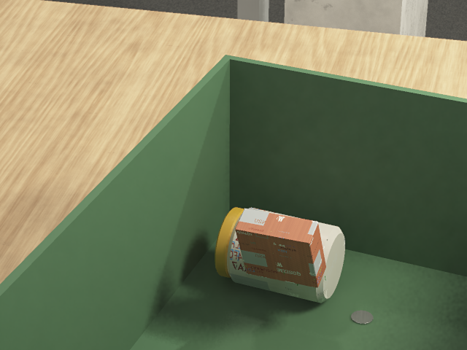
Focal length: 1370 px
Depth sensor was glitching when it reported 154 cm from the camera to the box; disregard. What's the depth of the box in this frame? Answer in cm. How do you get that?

Real size ≈ 9.0 cm
Edges: (238, 238), (323, 256)
Size in pixels = √((323 - 238)² + (256 - 238)²) = 87 px
Distance from the camera = focal length × real size / size in pixels = 1370 × 9.0 / 87 = 141.7 cm
